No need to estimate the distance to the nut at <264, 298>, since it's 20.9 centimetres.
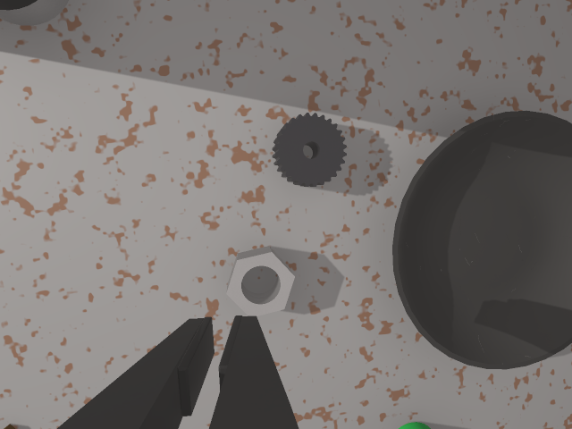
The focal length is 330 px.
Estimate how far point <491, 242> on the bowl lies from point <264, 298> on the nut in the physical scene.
16.6 centimetres
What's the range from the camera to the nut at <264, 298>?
20.9 centimetres
